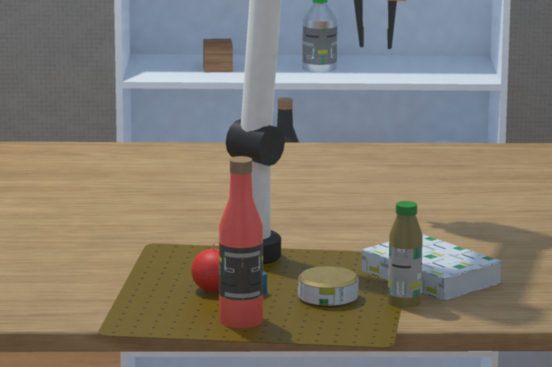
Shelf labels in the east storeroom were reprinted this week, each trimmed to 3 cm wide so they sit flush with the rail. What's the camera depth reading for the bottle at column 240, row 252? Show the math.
Actual size ≈ 23.7 cm
Edge pixels: (241, 156), (241, 327)
Size in the image = 327 - 156 = 171 px
Focal length ≈ 2290 px
Distance = focal length · actual size / size in the image = 2290 · 23.7 / 171 = 317.4 cm
